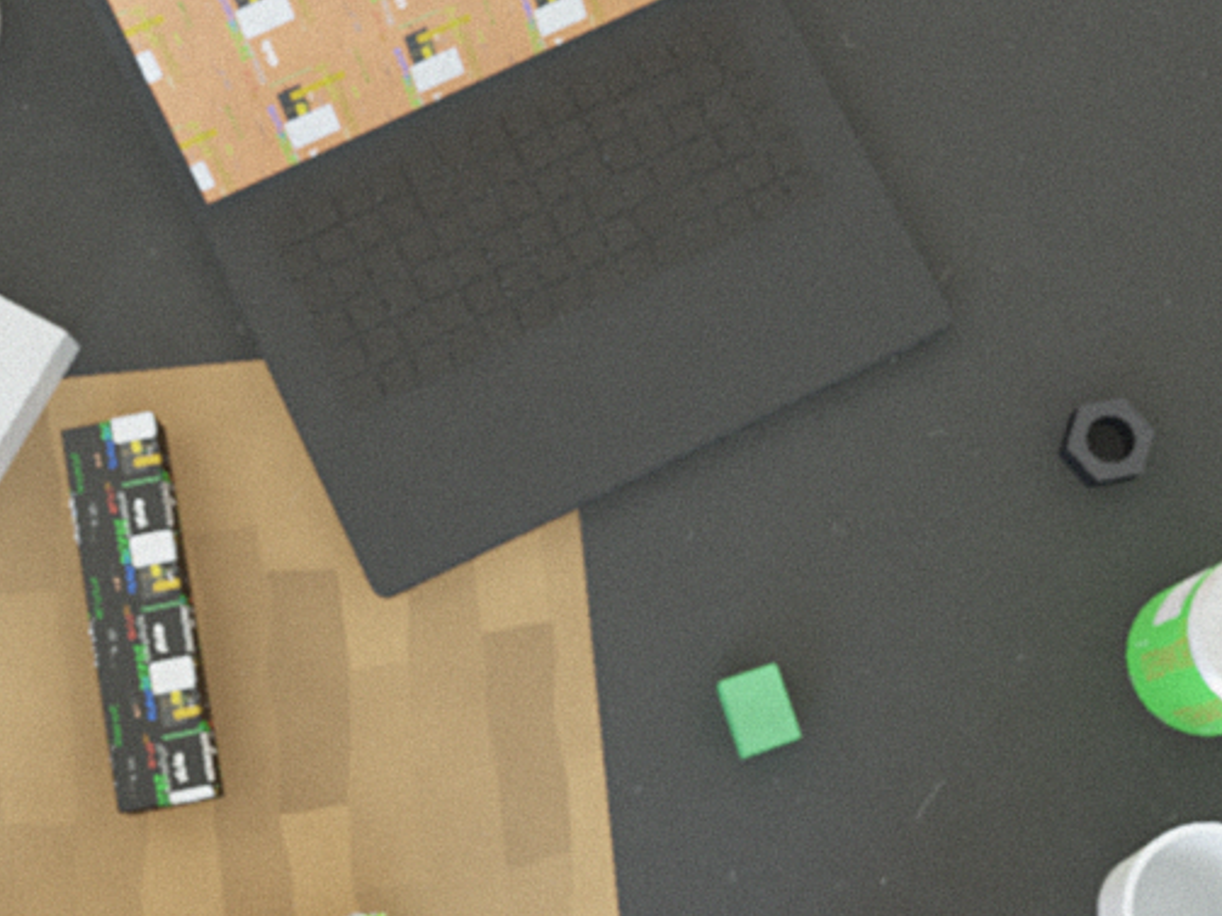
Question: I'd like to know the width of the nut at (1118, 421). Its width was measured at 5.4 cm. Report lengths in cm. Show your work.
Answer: Actual size = 5.4 cm (from the question)
No estimate is needed, so the answer is 5.4 cm.
